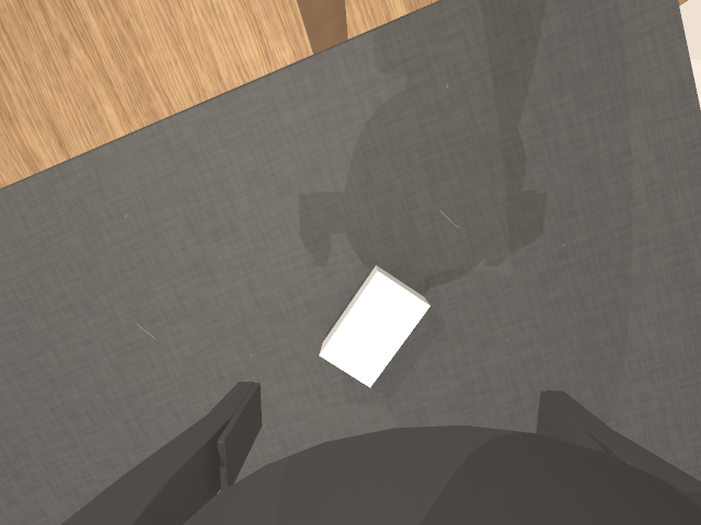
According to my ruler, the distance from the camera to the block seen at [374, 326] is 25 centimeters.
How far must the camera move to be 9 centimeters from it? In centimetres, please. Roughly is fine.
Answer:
16 centimeters
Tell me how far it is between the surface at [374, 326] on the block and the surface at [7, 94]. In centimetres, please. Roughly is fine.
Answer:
about 178 centimeters
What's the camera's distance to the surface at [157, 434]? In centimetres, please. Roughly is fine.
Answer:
about 30 centimeters
